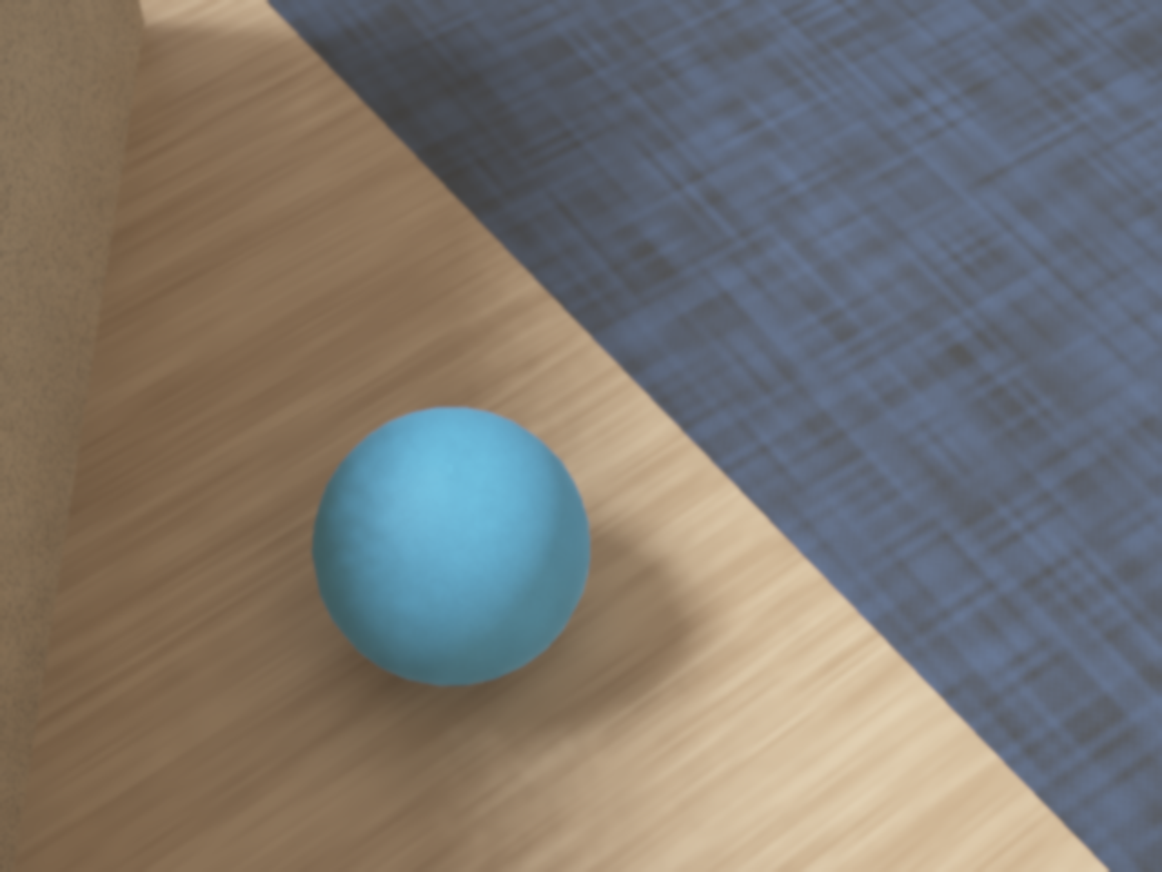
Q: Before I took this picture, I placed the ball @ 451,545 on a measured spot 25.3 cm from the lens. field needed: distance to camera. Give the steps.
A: Depth = 25.3 cm (your figure)
There's nothing to calculate: the depth is 25.3 cm.
